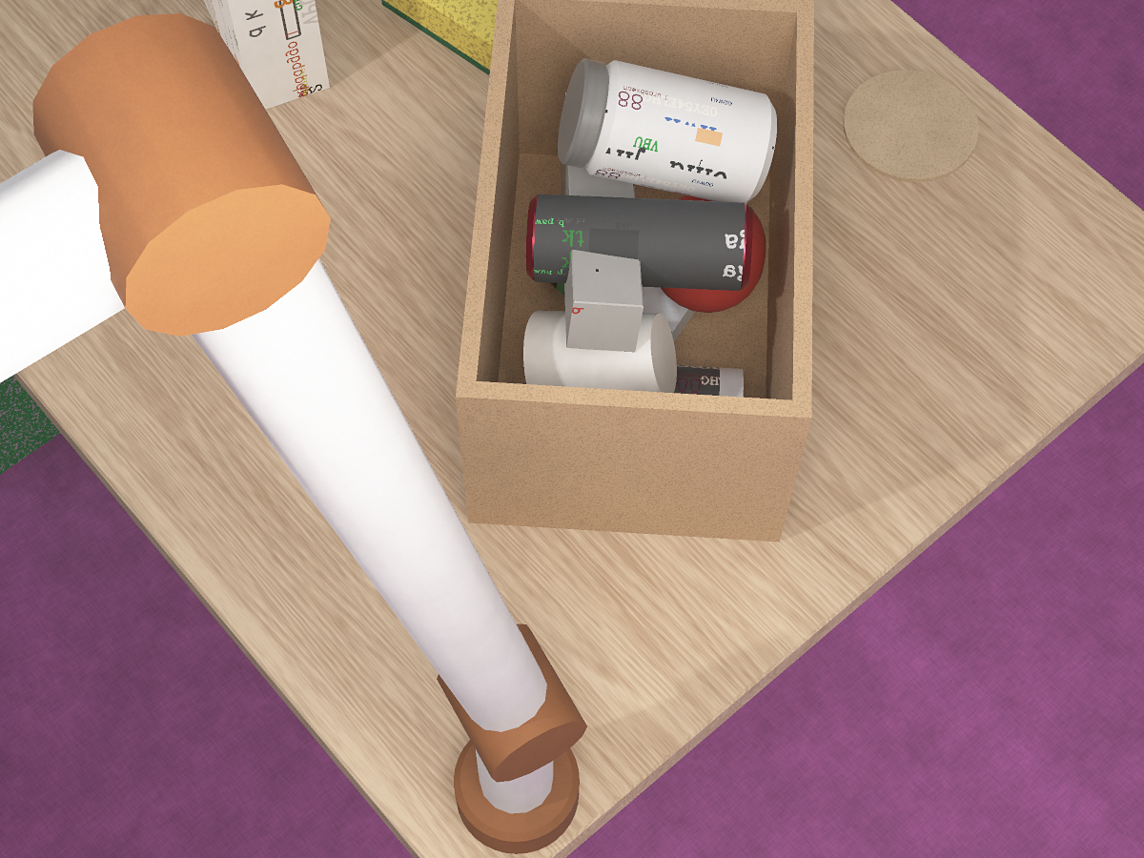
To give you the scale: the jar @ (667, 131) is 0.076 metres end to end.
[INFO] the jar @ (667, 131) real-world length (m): 0.076
